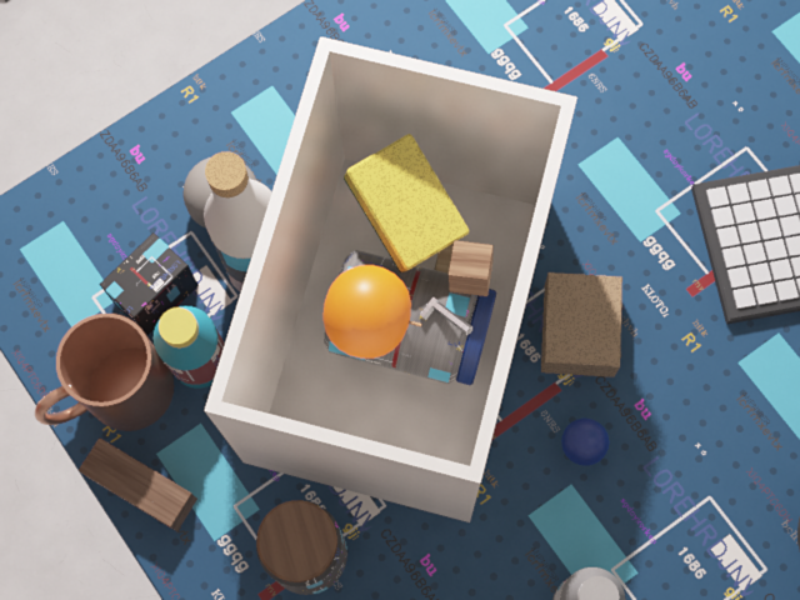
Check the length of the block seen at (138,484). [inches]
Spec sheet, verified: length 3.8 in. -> 3.8 in
